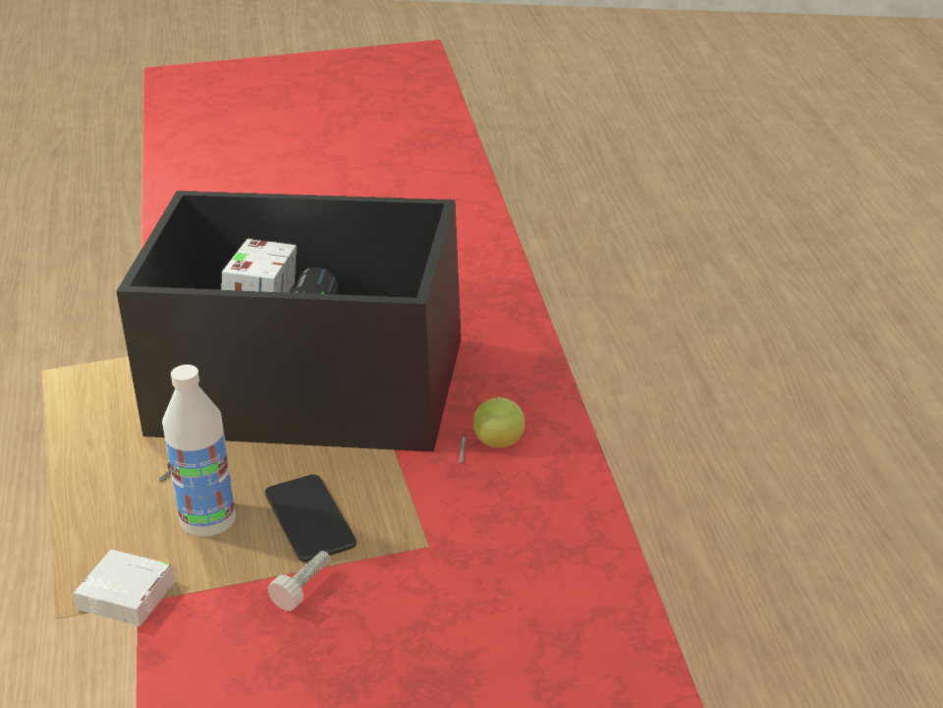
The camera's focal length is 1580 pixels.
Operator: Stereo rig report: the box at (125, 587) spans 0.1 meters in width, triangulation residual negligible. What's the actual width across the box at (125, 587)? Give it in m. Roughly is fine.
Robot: 0.1
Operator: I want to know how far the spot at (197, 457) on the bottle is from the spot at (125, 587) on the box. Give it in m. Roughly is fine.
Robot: 0.2
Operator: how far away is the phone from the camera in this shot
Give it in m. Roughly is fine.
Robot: 2.1
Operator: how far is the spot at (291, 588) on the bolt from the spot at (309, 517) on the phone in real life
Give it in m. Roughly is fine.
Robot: 0.2
